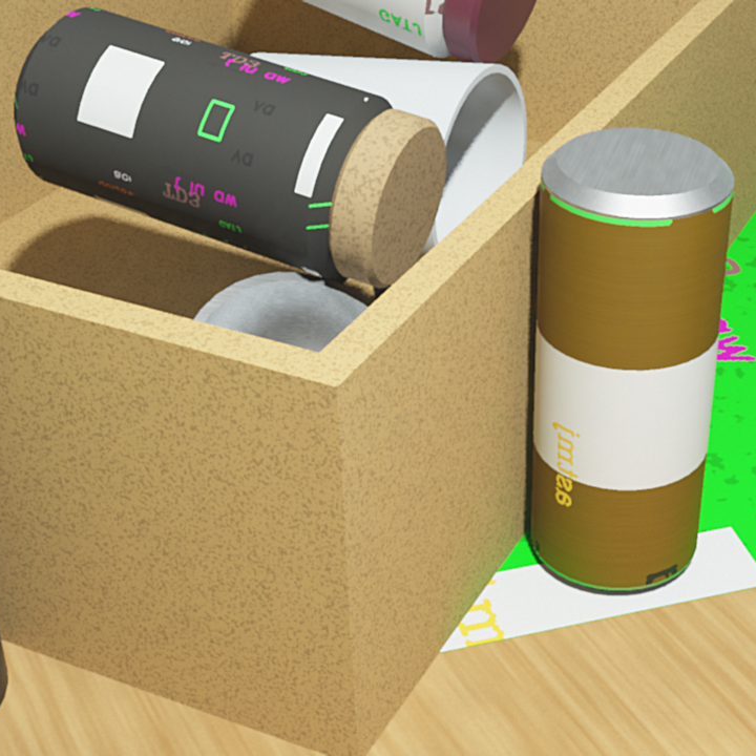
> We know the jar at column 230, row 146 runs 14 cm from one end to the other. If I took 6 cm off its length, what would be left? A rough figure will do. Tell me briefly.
Going by the figure you gave, it's 8 cm.
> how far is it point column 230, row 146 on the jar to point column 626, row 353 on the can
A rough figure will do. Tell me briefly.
It comes to 15 cm.
